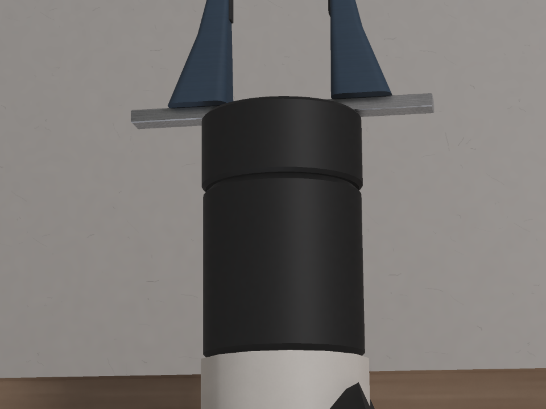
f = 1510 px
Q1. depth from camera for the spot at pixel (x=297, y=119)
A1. 0.634 m

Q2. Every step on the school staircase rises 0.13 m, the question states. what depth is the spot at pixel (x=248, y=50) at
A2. 1.567 m

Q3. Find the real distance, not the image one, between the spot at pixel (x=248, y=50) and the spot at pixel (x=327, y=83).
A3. 0.091 m

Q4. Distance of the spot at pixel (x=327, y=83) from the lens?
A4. 1.546 m

